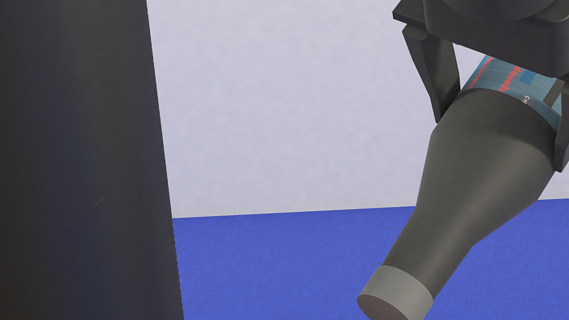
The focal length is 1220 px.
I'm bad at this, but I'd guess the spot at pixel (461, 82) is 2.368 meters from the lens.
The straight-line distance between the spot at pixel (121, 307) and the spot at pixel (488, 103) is 0.401 meters.
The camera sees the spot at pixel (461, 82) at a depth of 2.806 meters.
